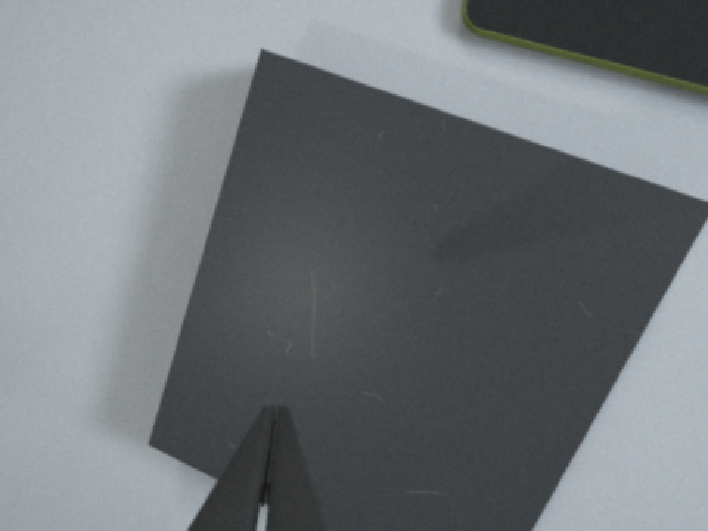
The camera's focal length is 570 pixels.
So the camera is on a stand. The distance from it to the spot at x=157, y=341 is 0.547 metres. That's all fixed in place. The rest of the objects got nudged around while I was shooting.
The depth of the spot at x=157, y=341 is 0.547 metres.
